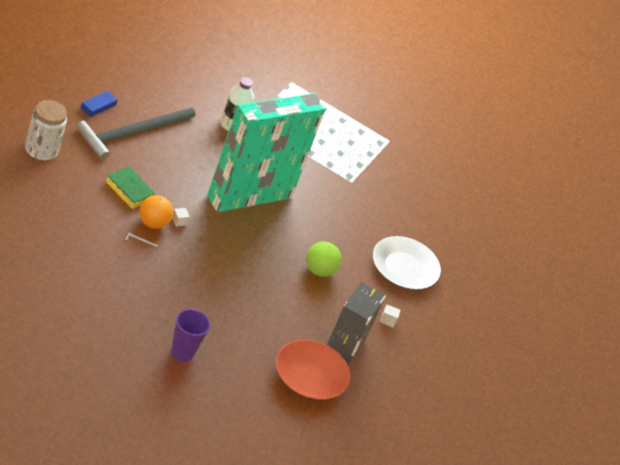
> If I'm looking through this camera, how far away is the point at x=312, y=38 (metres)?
approximately 5.03 metres
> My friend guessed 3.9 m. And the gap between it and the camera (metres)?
approximately 5.03 metres
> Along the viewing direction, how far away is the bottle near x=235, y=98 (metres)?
approximately 4.61 metres
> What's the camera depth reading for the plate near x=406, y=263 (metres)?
approximately 4.51 metres
